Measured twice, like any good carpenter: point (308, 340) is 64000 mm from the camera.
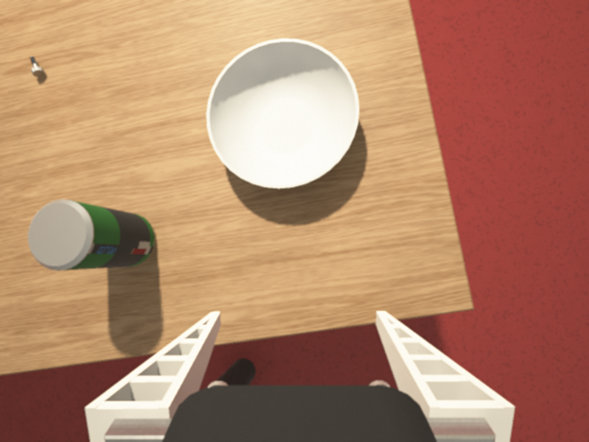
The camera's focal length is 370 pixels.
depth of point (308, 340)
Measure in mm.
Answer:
64000 mm can't be right. It looks like about 1311 mm.
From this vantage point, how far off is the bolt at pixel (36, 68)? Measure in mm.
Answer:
~482 mm.
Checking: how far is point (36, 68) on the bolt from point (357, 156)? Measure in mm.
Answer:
~433 mm.
